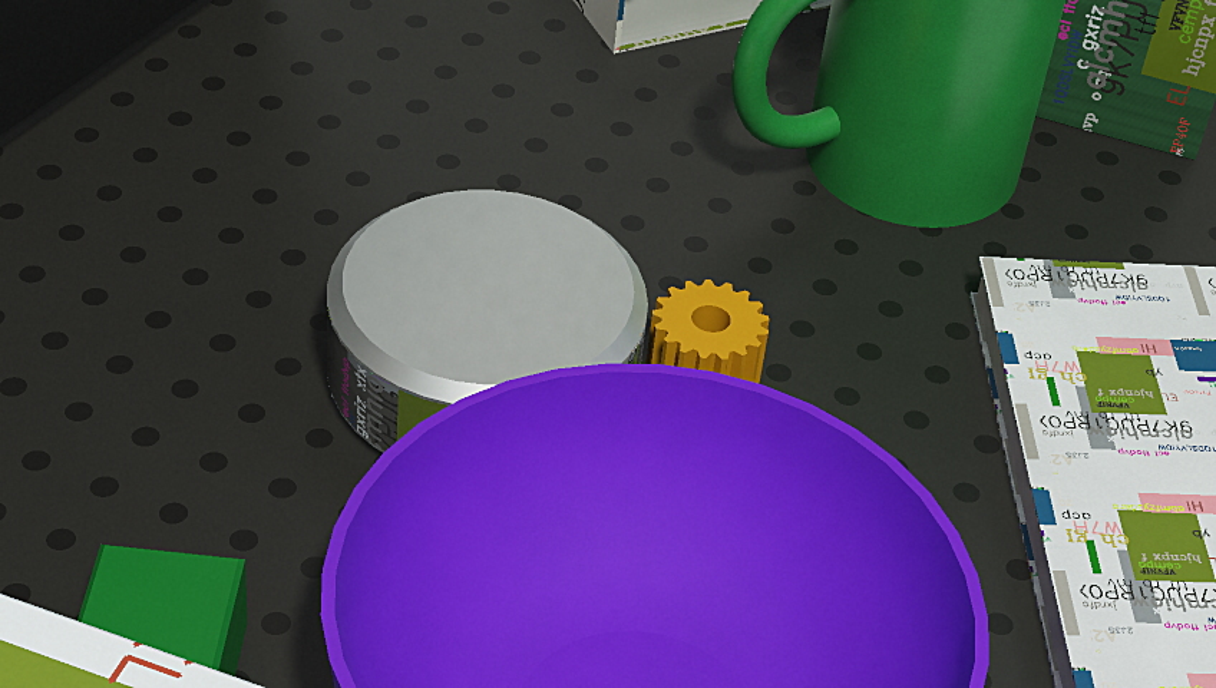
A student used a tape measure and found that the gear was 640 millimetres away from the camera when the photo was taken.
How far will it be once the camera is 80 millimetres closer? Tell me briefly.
That would be 560 millimetres.

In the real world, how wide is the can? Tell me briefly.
The width across the can works out to 85 millimetres.

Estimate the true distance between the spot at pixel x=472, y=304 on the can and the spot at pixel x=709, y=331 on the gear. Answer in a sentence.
Taking depth into account, the spot at pixel x=472, y=304 on the can and the spot at pixel x=709, y=331 on the gear are 75 millimetres apart.

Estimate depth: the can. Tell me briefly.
The camera depth at the can is 601 millimetres.

